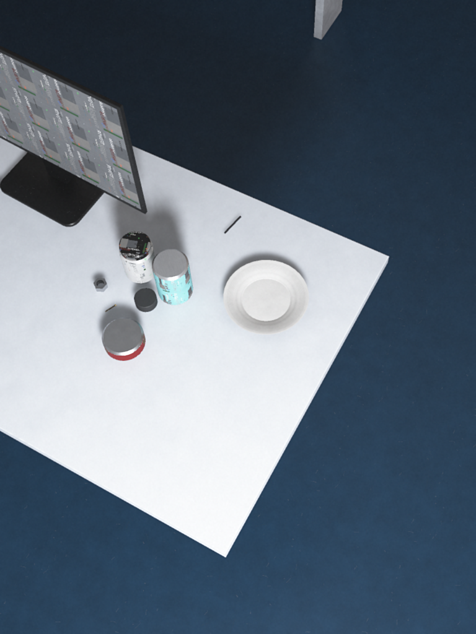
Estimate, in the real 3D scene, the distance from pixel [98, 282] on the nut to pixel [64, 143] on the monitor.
0.29 metres

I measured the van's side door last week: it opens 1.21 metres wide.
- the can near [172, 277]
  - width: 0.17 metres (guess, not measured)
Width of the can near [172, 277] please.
0.07 metres

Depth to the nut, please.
1.76 metres

